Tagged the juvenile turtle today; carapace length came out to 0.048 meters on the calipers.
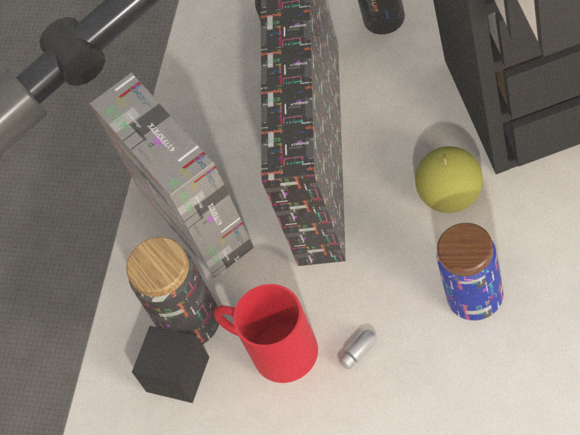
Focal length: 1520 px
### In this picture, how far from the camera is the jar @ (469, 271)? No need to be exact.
1.6 meters.

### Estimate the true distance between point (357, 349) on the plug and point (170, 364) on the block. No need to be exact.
0.2 meters.

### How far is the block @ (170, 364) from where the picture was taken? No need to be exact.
1.7 meters.

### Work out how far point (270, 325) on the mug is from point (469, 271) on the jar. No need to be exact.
0.3 meters.

